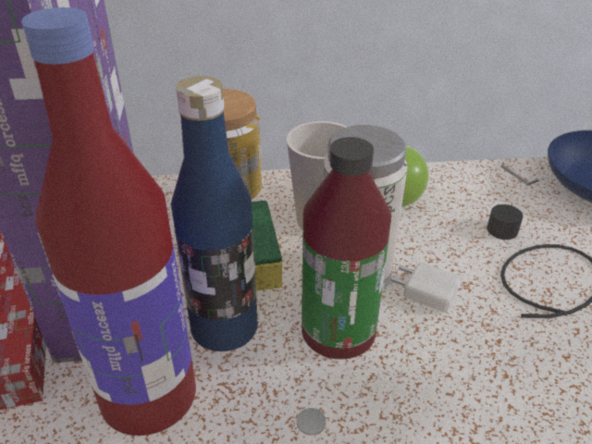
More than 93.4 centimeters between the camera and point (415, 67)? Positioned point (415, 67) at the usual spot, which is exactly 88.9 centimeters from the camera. No.
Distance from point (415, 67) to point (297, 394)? Measured point to point, point (297, 394) and point (415, 67) are 60.8 centimeters apart.
